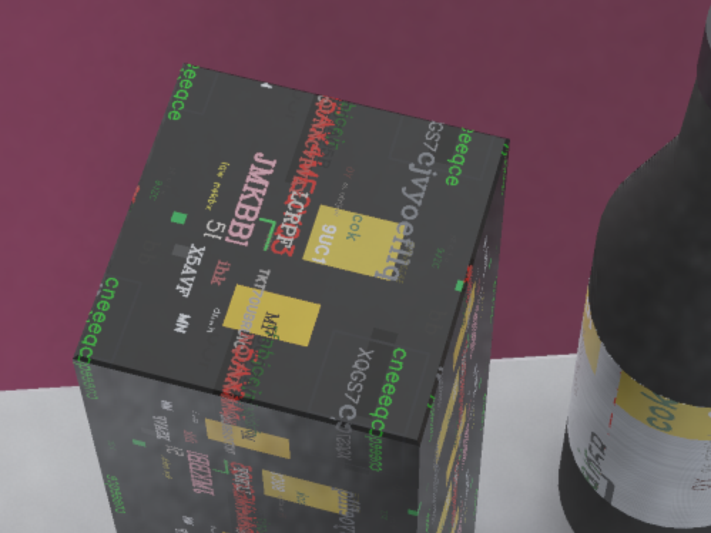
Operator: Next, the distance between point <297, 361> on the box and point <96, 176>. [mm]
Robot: Approximately 1256 millimetres
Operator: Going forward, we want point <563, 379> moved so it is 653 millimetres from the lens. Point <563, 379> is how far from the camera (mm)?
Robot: Approximately 705 millimetres
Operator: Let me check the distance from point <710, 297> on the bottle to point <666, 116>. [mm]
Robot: Approximately 1206 millimetres
